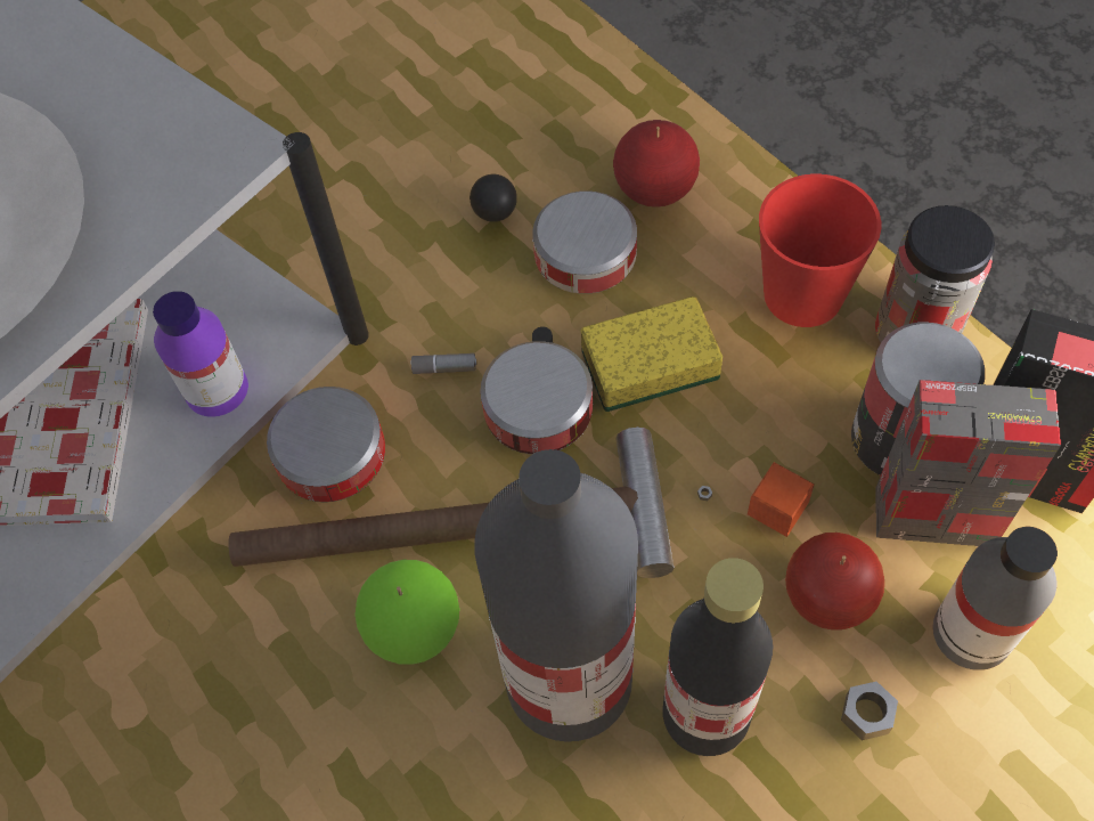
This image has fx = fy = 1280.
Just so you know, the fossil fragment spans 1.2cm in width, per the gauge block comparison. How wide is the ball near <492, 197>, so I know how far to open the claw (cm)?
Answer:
Approx. 3.9cm.
